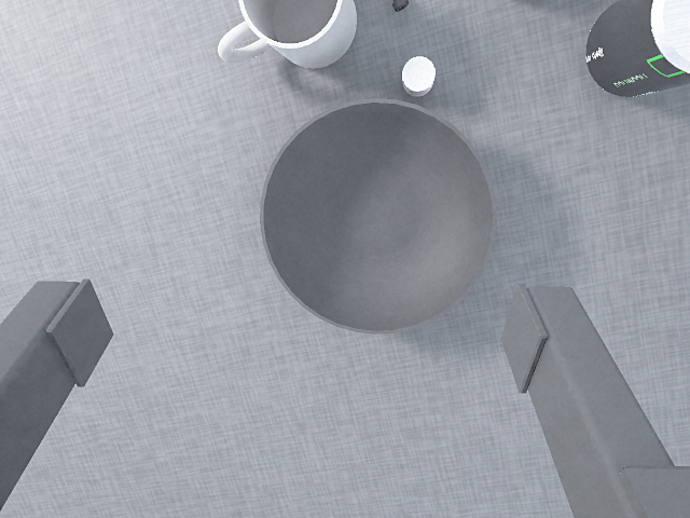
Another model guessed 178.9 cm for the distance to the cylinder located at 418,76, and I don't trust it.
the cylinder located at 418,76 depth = 35.1 cm
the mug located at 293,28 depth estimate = 38.4 cm
